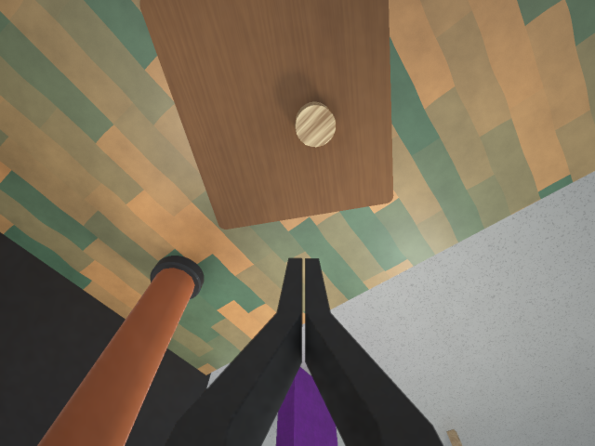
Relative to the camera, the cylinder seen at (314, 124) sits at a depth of 36 cm.
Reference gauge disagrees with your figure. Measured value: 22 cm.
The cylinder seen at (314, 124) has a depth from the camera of 22 cm.
